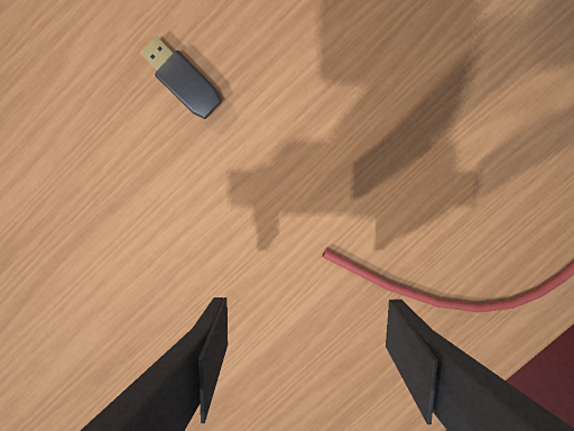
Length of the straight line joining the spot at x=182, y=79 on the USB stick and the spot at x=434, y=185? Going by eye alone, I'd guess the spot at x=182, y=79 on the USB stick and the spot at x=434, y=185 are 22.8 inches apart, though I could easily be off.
The straight-line distance between the spot at x=182, y=79 on the USB stick and the spot at x=434, y=185 is 5.9 inches.
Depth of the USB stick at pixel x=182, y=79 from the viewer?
The USB stick at pixel x=182, y=79 sits 6.6 inches from the camera.
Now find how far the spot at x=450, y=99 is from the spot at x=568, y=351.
Going straight from the spot at x=568, y=351 to the spot at x=450, y=99 covers 46.4 inches.
